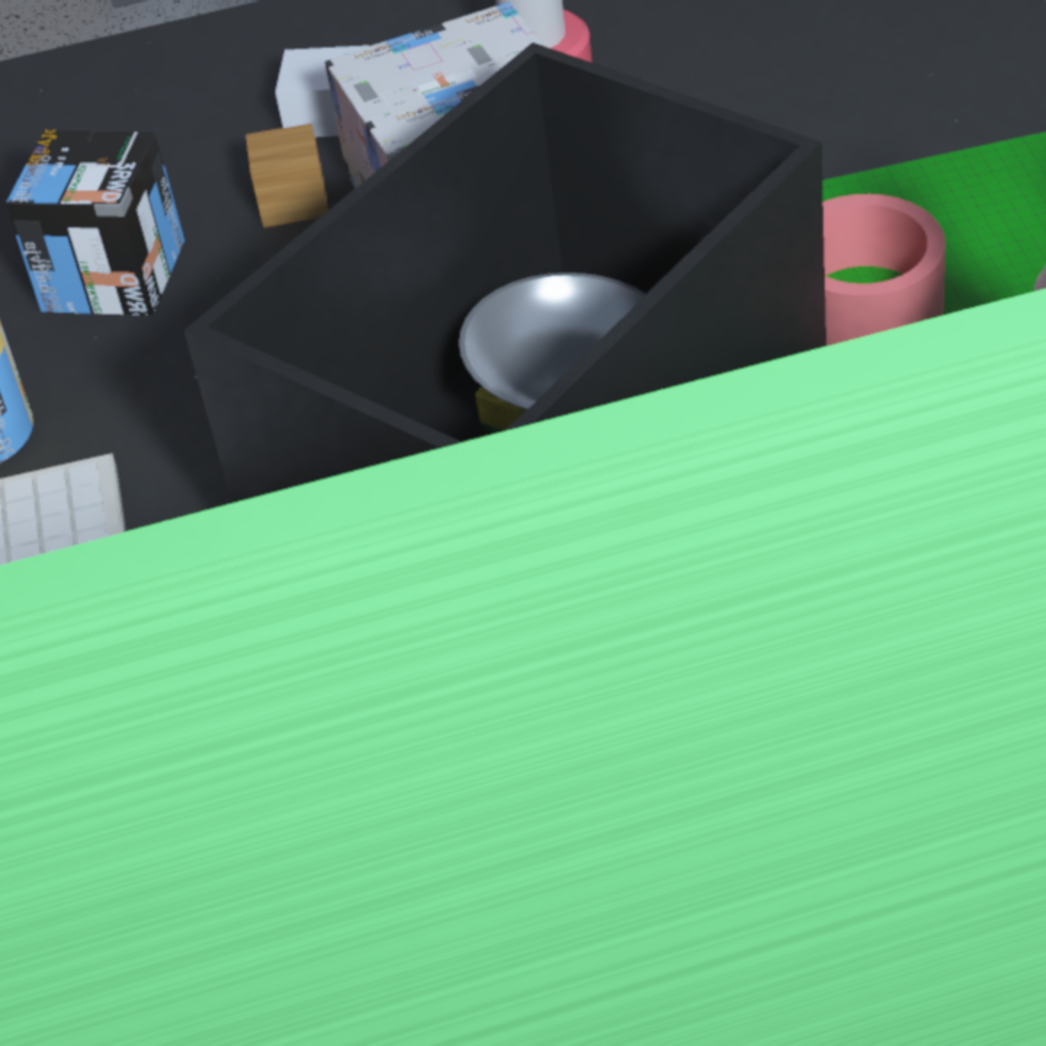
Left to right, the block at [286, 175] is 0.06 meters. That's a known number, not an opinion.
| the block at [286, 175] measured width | 0.06 meters |
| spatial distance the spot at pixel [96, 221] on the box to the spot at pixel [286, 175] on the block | 0.19 meters |
